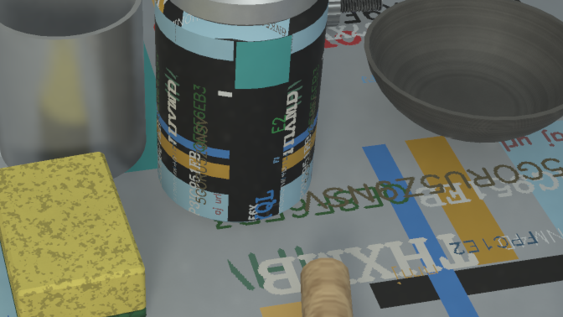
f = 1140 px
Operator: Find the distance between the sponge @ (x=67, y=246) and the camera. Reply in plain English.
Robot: Approximately 0.552 m.
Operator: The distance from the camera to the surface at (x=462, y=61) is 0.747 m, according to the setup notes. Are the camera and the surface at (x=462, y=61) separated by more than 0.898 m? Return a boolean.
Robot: false
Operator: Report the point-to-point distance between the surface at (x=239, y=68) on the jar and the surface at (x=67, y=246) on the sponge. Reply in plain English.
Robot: 0.121 m
